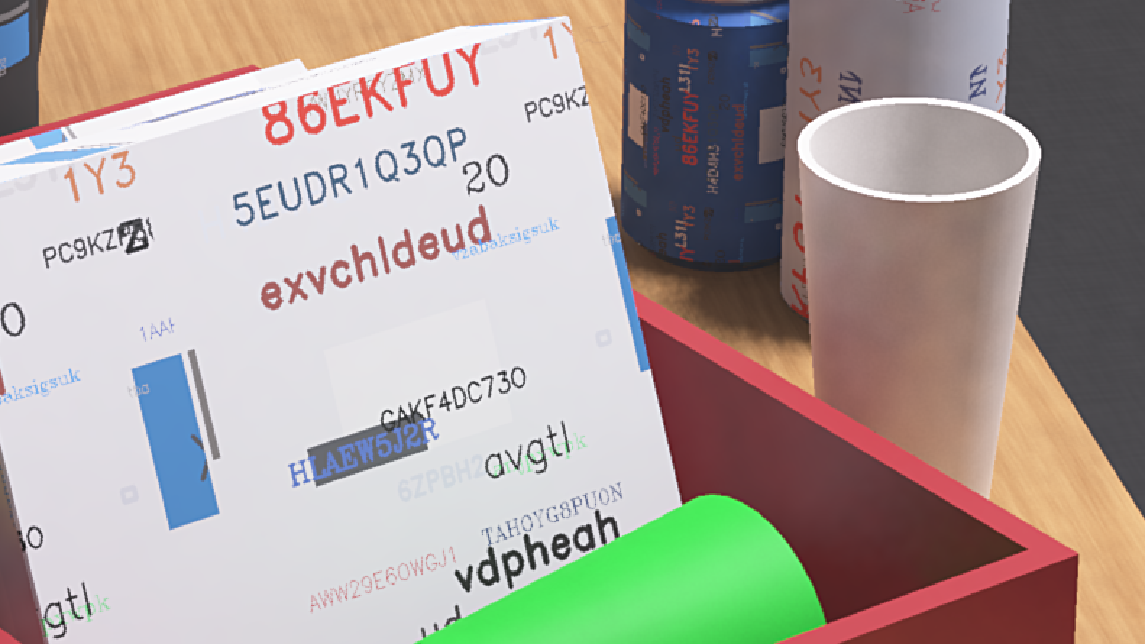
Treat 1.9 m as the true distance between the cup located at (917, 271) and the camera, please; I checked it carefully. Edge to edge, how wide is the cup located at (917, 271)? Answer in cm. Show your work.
Depth = 190.0 cm (from the question)
Edges: (806, 275), (1017, 307)
Apparent span = √((1017 − 806)² + (307 − 275)²) = 213 px
Focal length ≈ 6570 px
Actual span = depth × apparent span / focal length = 190.0 × 213 / 6570 = 6.2 cm
